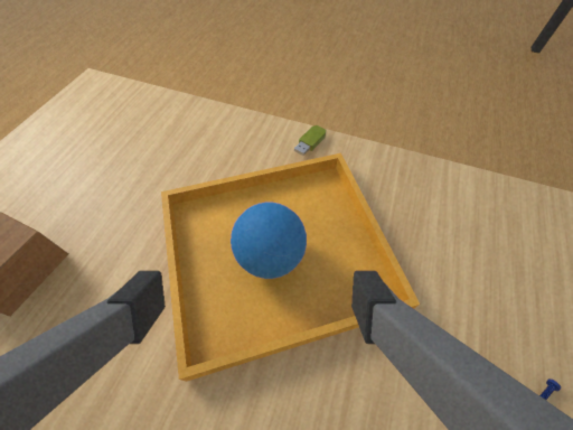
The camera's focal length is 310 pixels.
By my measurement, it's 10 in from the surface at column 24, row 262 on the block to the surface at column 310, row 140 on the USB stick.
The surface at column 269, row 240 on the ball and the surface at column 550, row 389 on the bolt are 8 in apart.
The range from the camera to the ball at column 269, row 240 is 7.8 in.
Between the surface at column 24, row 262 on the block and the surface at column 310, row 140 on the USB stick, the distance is 10 in.
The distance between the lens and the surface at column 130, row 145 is 12.5 in.
